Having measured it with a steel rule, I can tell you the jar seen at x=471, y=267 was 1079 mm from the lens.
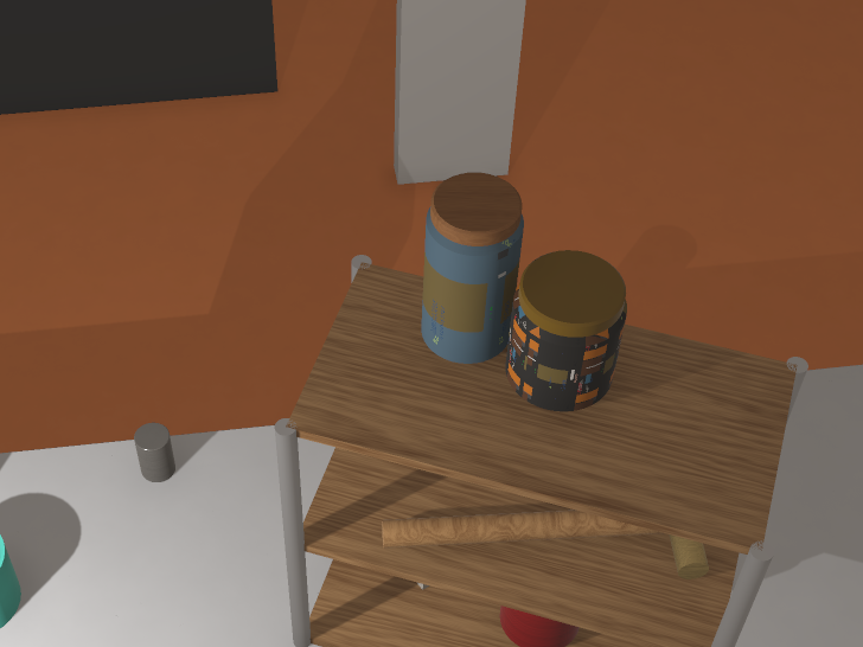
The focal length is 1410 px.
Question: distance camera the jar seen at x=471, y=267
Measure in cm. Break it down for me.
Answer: Depth ≈ 107.9 cm (from the question)
There's nothing to calculate: the depth is 107.9 cm.
